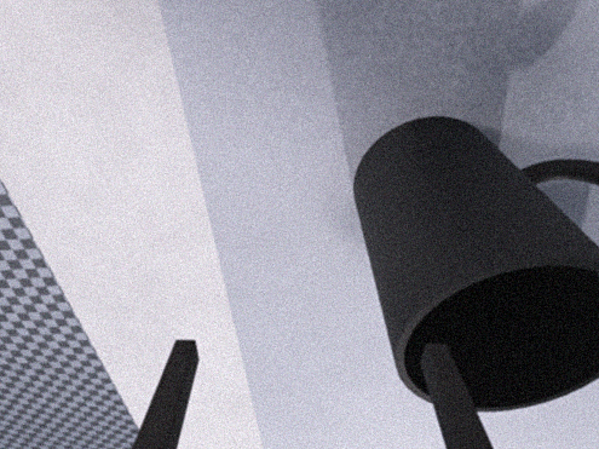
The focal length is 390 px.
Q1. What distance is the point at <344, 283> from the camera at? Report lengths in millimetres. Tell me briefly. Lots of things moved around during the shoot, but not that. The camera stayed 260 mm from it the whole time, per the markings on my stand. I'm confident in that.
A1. I'll go with the given 260 mm.

